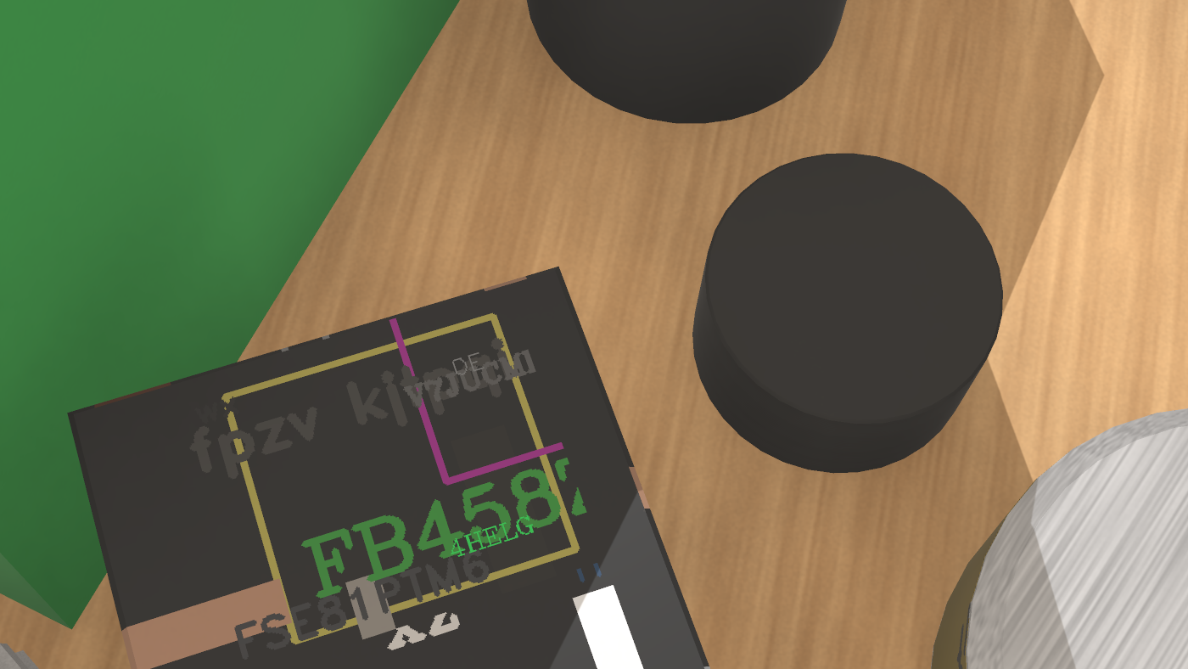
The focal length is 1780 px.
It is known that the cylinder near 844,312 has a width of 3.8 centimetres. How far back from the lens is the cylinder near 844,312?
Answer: 23 centimetres
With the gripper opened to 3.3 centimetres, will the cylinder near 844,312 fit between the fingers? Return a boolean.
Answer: false
